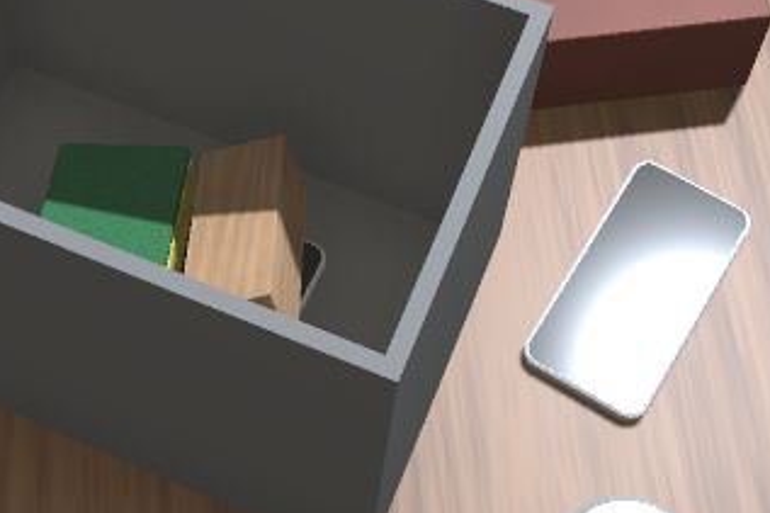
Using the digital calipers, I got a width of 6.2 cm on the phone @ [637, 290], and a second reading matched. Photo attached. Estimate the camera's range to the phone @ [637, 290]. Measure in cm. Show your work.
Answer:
Physical size ≈ 6.2 cm, as given
Opposite edges: (578, 255), (696, 323)
Size in pixels = √((696 - 578)² + (323 - 255)²) = 136 px
Focal length ≈ 1960 px
Depth = focal length · physical size / size in pixels = 1960 · 6.2 / 136 = 89.4 cm
